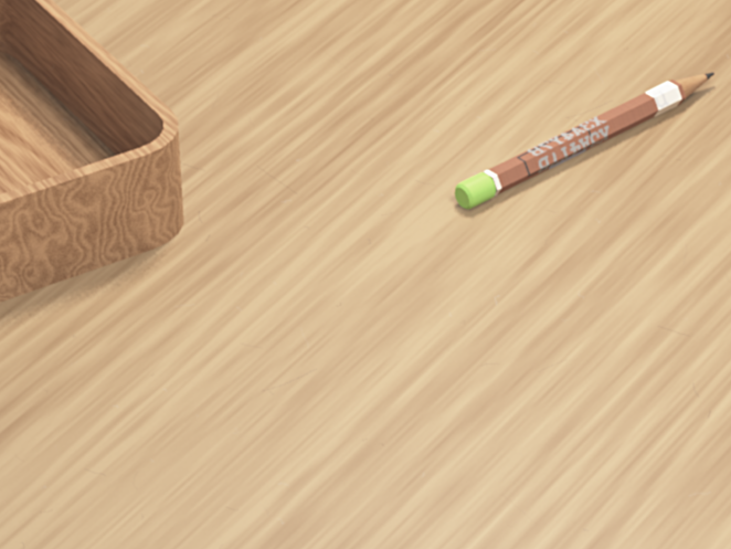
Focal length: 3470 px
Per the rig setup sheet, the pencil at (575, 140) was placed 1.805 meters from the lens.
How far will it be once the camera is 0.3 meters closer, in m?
1.505 meters.
